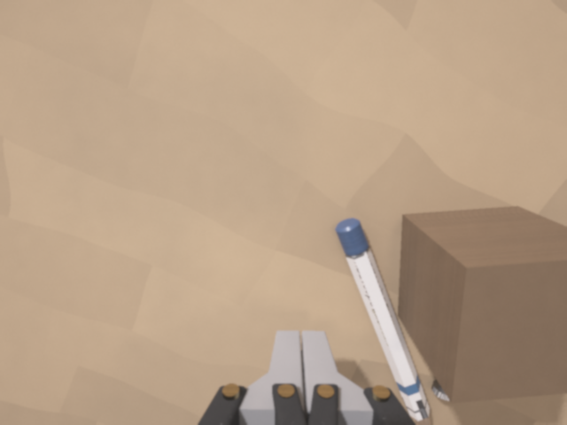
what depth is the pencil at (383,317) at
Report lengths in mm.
139mm
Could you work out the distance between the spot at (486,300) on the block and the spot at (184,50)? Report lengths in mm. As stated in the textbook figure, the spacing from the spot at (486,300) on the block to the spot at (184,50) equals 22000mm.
That 22000mm doesn't fit this picture. I'd estimate 119mm.
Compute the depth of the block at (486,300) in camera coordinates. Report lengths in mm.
96mm
